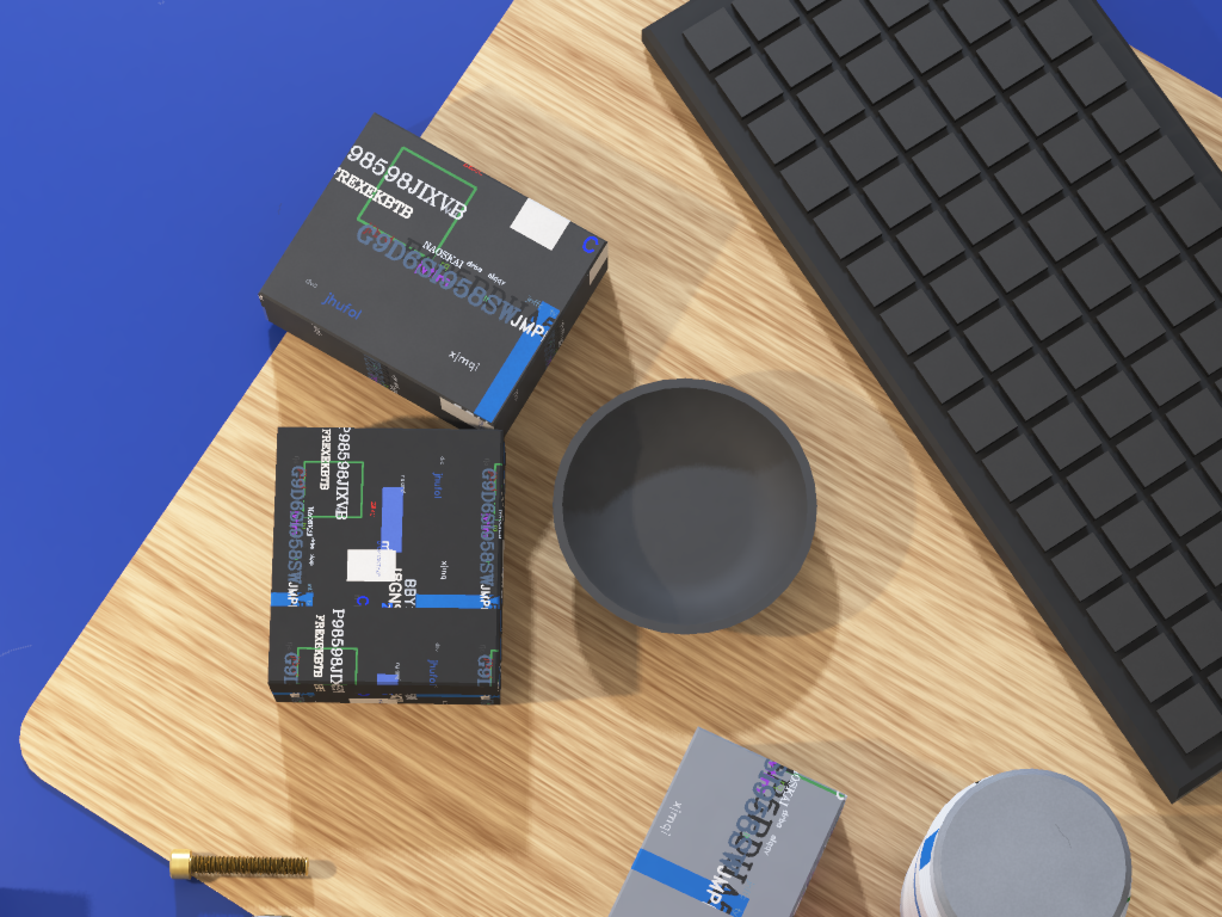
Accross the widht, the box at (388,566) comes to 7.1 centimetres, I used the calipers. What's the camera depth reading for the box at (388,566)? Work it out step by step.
Physical size = 7.1 cm (given)
Endpoints: (272, 563), (502, 568)
Apparent size = √((502 − 272)² + (568 − 563)²) = 230 px
Focal length ≈ 3600 px
Distance from the camera = focal length × physical size / apparent size = 3600 × 7.1 / 230 = 111.1 cm
